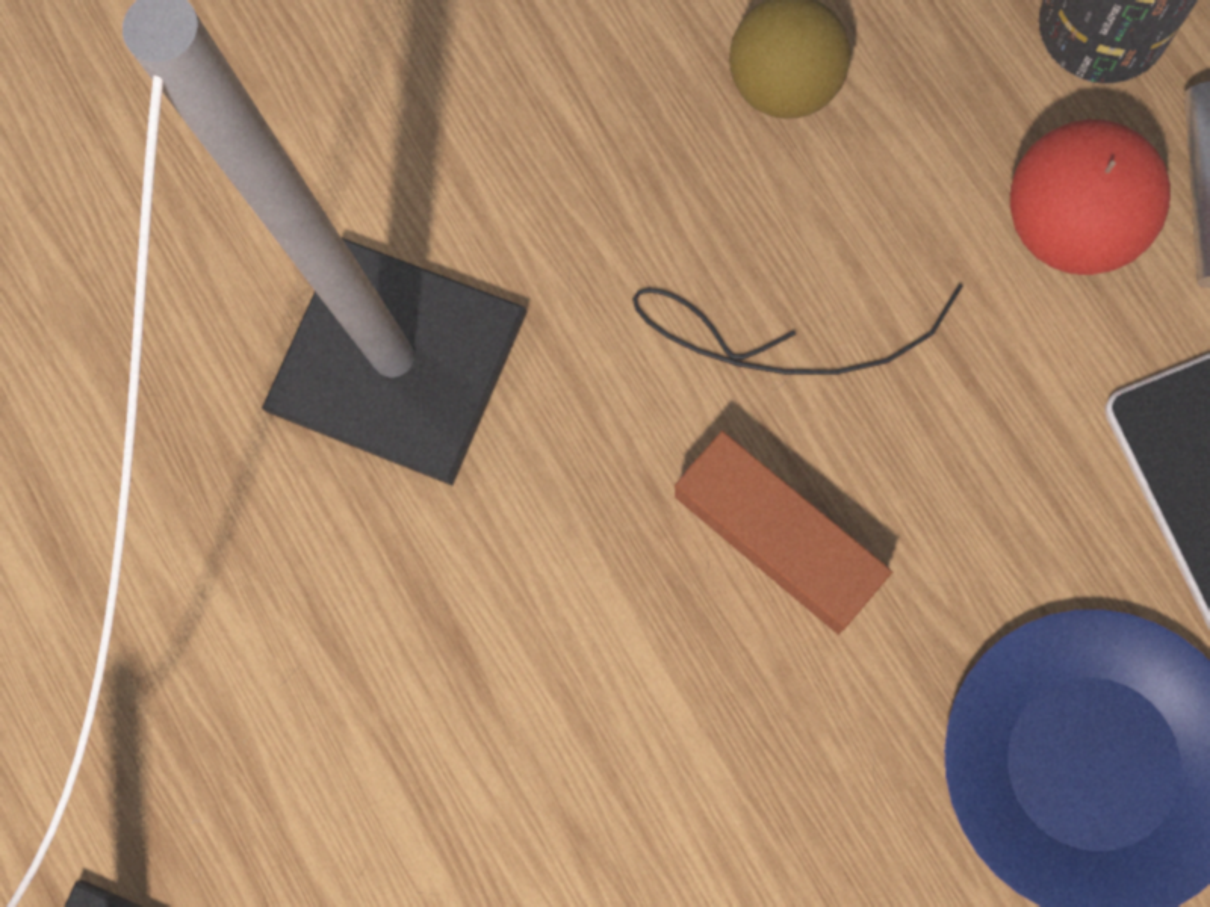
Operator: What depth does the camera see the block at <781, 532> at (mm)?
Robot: ~806 millimeters
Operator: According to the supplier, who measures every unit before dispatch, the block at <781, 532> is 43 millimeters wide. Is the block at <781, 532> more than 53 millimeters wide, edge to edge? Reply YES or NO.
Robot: NO
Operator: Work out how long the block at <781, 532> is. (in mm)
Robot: ~113 millimeters
